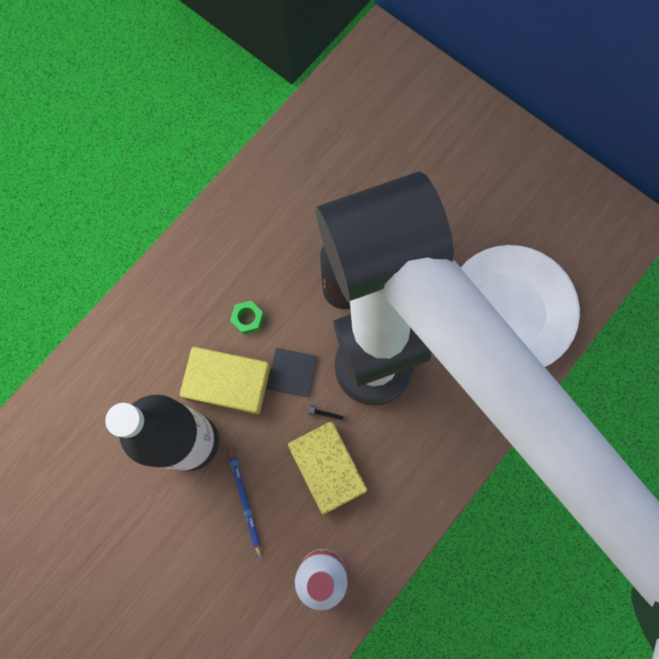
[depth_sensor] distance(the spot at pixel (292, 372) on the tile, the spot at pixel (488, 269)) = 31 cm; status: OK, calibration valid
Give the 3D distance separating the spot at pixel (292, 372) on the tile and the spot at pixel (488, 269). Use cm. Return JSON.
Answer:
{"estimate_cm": 31}
